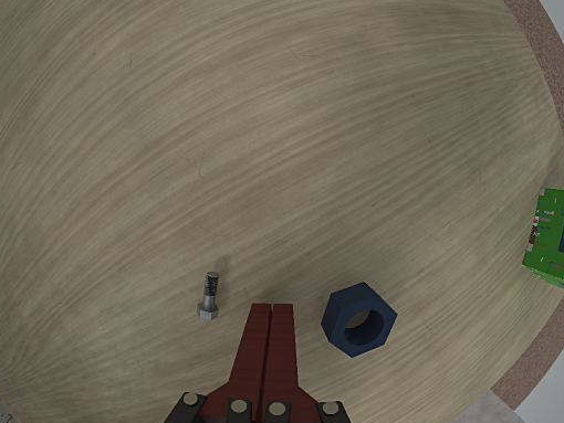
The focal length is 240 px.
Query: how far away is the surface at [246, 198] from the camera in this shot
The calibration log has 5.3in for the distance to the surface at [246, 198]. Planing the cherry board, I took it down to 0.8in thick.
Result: 5.3in
